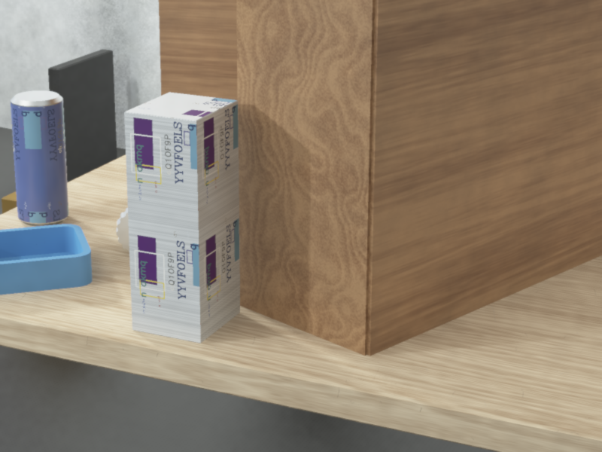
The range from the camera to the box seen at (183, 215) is 115.3 cm.
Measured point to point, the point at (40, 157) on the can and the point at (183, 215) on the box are 33.8 cm apart.
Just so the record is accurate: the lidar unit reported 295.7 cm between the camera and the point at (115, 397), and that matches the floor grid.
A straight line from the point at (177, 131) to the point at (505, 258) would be 33.4 cm long.
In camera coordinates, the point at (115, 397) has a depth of 295.7 cm.
